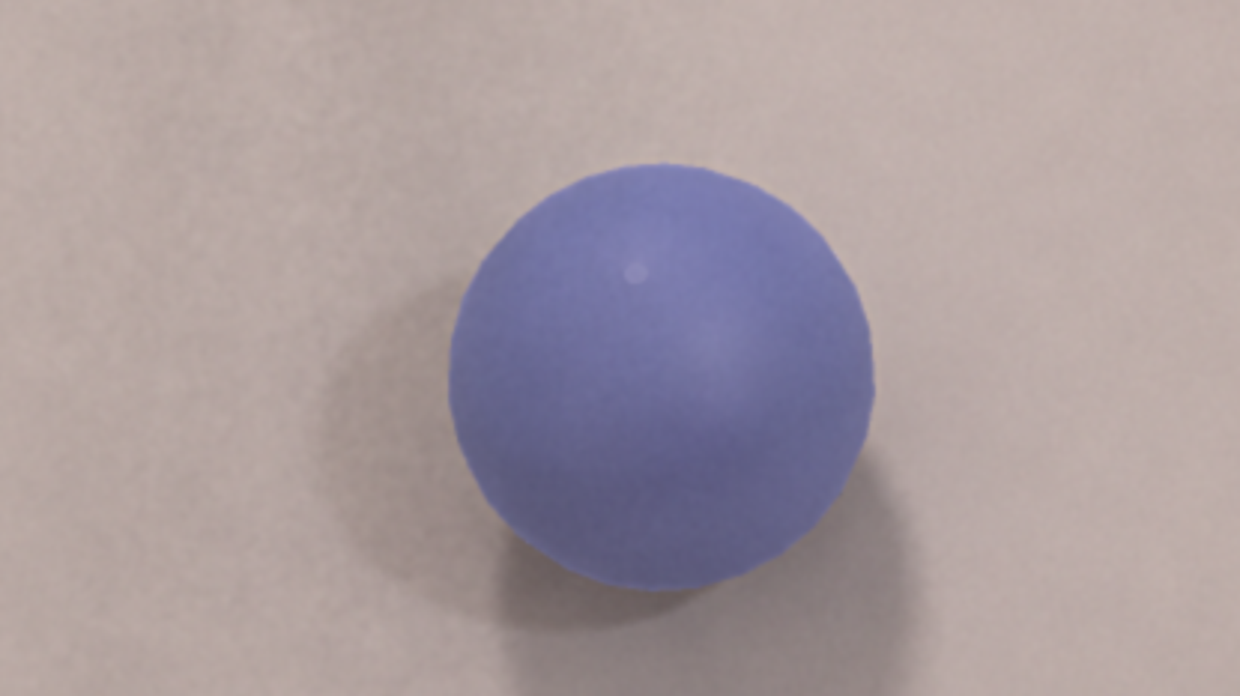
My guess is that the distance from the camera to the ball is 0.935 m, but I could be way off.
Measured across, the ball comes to 0.064 m.
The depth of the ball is 0.416 m.
